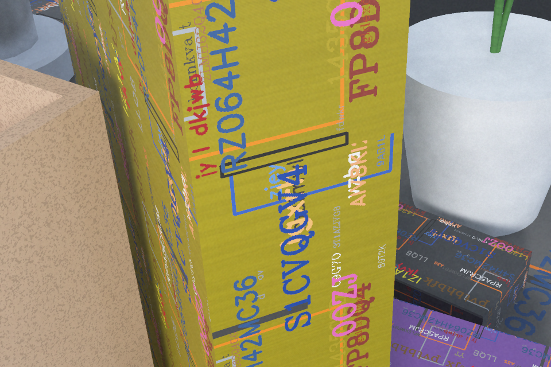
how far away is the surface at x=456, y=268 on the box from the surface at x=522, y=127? From the surface at x=456, y=268 on the box to the surface at x=522, y=127 it is 8.7 centimeters.
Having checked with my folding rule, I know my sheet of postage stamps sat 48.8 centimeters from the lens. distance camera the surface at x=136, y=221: The scene depth at the surface at x=136, y=221 is 29.6 centimeters.
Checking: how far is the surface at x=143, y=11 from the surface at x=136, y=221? From the surface at x=143, y=11 to the surface at x=136, y=221 it is 13.5 centimeters.
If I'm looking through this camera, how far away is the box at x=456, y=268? The depth of the box at x=456, y=268 is 44.2 centimeters.
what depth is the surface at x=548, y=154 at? The camera is separated from the surface at x=548, y=154 by 46.4 centimeters.
